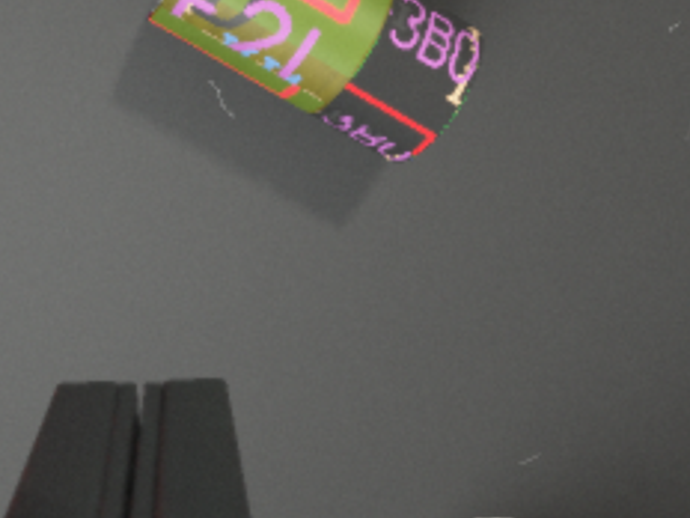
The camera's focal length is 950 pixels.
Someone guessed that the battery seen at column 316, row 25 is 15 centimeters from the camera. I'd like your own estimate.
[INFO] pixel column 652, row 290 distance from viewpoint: 25.7 centimeters
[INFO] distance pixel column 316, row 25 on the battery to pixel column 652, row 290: 12.5 centimeters
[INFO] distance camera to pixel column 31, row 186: 21.8 centimeters
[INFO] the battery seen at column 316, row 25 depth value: 17.8 centimeters
